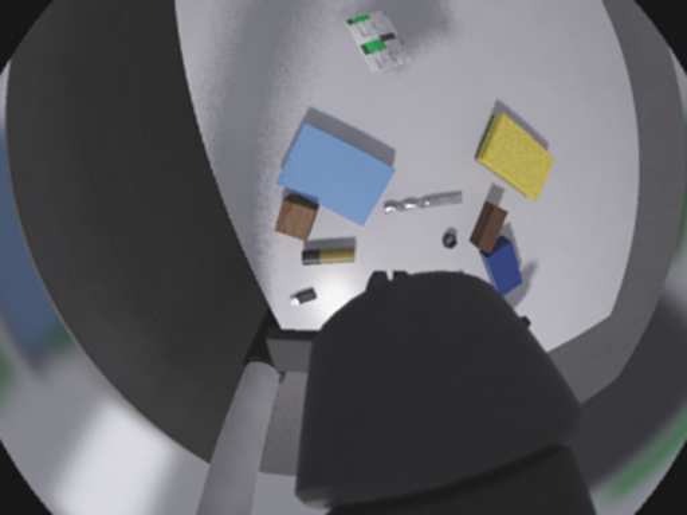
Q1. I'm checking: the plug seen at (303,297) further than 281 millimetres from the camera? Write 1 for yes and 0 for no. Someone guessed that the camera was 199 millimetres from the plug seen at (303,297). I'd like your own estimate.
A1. 1

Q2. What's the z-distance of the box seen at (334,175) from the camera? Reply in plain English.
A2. Roughly 261 millimetres from the viewpoint.

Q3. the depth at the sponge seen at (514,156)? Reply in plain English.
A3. Estimated at 235 millimetres.

